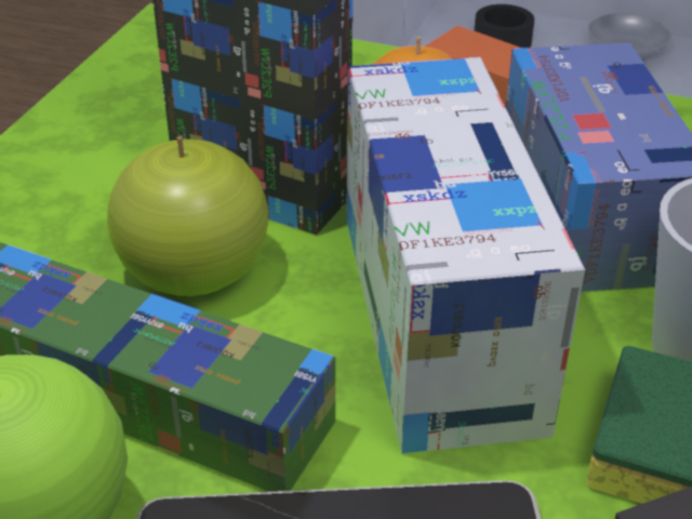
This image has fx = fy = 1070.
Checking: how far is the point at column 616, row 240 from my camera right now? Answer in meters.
0.513m.
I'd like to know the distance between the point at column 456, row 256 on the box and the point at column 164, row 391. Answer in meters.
0.128m.
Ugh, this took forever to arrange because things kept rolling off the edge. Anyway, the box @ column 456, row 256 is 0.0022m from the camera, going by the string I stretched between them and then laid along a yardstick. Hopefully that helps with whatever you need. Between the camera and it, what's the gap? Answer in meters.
I think there's been a mix-up: it looks like 0.402m, not 0.0022m.
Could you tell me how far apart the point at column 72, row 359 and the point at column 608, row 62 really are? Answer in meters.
0.323m.
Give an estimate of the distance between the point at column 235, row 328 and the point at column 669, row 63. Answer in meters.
1.567m.
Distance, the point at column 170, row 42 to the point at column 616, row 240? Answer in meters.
0.241m.
